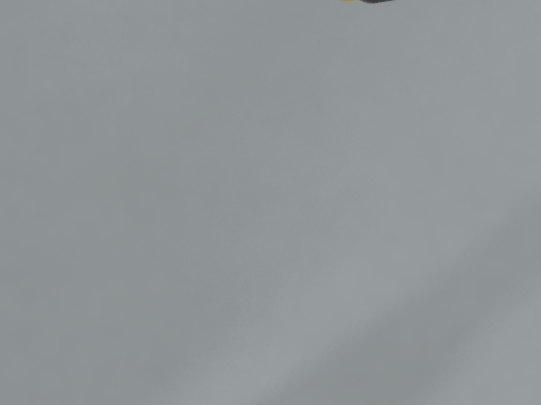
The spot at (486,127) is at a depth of 1.79 m.
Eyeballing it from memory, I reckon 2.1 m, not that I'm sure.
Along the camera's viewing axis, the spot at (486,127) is 1.79 m out.
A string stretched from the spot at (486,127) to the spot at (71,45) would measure 0.33 m.
